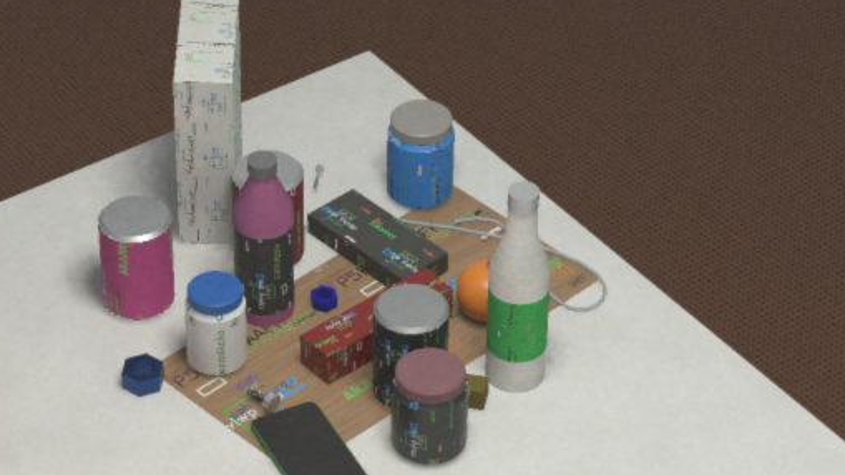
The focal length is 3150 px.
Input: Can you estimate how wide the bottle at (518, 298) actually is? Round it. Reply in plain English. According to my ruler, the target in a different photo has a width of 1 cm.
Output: Somewhere near 6 cm.
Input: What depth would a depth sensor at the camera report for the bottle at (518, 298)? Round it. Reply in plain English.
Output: It's 305 cm away.
